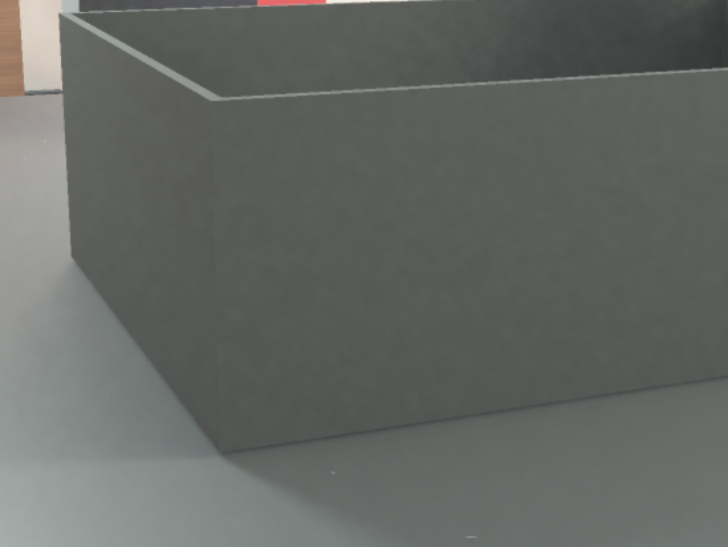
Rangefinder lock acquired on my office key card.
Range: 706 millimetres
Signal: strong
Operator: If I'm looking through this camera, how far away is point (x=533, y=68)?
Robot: ~788 millimetres.
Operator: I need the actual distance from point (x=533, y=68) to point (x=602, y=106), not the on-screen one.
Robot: ~280 millimetres.
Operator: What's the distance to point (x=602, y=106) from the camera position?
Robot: ~513 millimetres.
